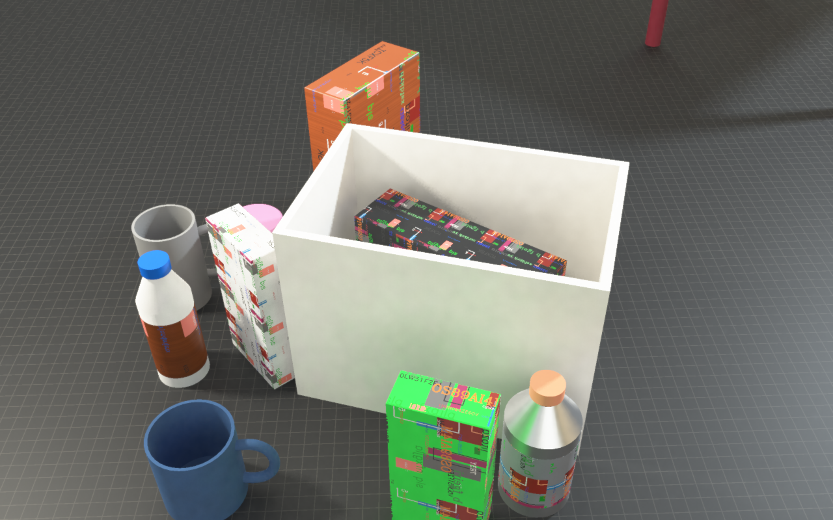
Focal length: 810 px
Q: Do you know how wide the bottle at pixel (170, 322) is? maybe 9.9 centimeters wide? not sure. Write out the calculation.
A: Distance from the camera ≈ 82.9 cm
Endpoints: (143, 326), (196, 310)
Size in the image = sqrt((196 - 143)^2 + (326 - 310)^2) = 55 px
Real size = distance from the camera * size in the image / focal length = 82.9 * 55 / 810 = 5.6 cm
